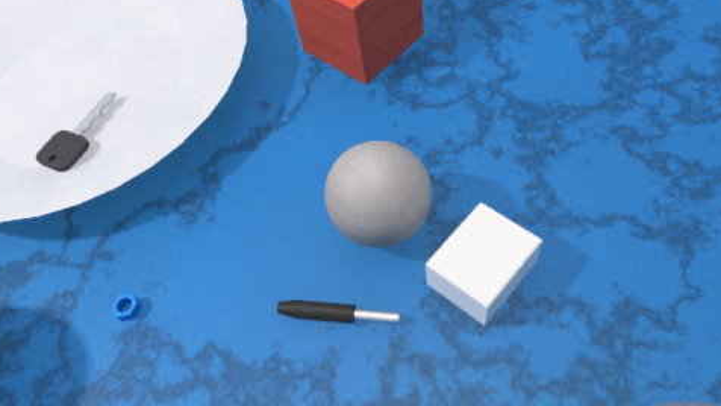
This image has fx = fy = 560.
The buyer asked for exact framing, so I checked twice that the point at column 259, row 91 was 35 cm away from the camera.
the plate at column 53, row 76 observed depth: 37.7 cm
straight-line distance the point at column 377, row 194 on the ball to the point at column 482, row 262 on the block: 5.4 cm
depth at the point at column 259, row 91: 35 cm
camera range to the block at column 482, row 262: 24.1 cm
